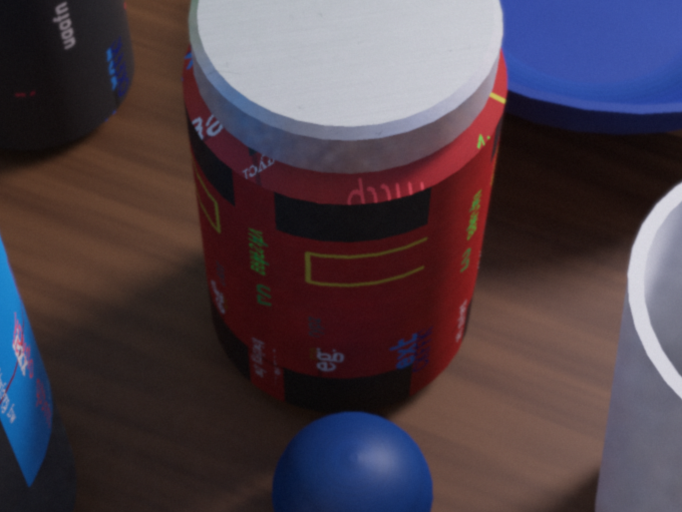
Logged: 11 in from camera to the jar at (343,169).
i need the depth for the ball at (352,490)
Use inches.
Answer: roughly 12.4 in
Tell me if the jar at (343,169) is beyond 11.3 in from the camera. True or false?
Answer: false
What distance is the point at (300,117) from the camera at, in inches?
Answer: roughly 10.7 in
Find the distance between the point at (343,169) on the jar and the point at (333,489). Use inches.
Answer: roughly 3.1 in
